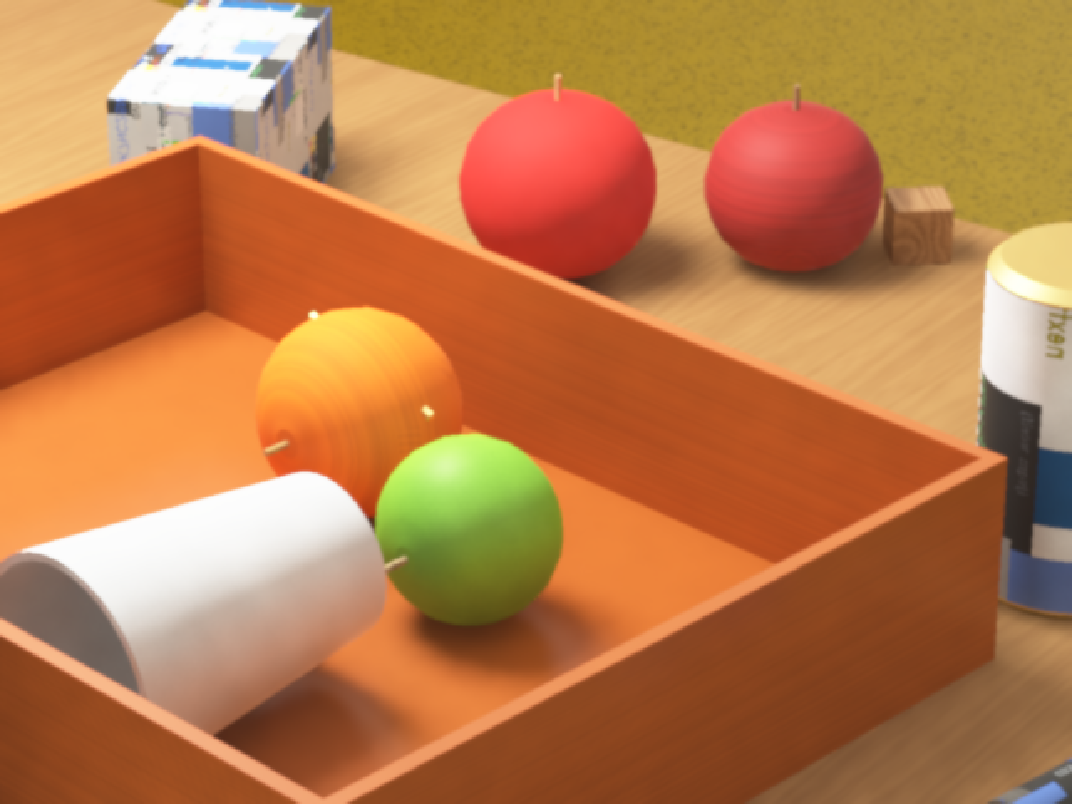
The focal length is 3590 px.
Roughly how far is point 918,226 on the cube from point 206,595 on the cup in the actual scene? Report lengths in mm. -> around 481 mm
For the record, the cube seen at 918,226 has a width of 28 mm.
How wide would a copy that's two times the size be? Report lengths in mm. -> 56 mm
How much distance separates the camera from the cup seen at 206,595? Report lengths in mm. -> around 1075 mm
